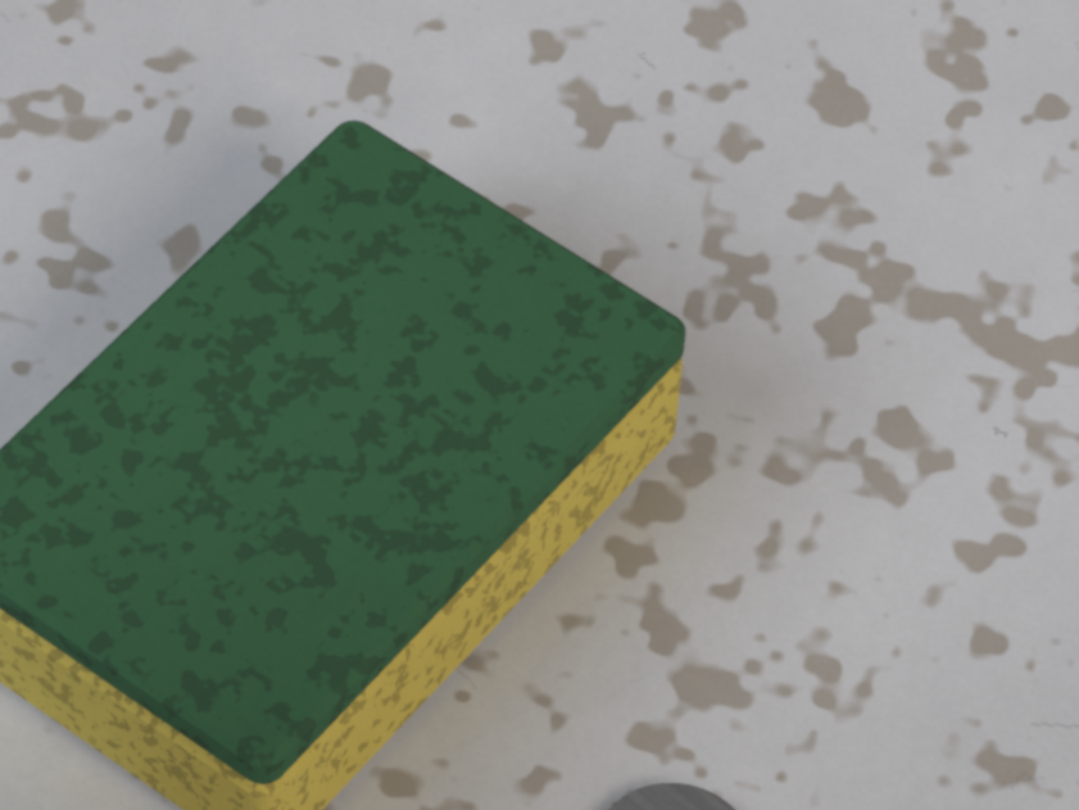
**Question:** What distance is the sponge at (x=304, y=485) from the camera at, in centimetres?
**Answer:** 63.2 cm

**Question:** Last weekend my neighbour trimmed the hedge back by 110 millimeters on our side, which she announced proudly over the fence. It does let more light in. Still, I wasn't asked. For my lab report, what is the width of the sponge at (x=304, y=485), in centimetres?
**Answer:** 6.2 cm

